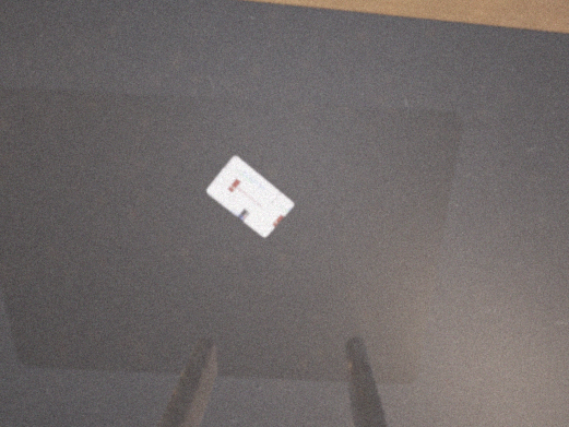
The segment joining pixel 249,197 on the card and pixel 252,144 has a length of 60 mm.
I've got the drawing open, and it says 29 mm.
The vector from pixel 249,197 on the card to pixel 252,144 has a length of 29 mm.
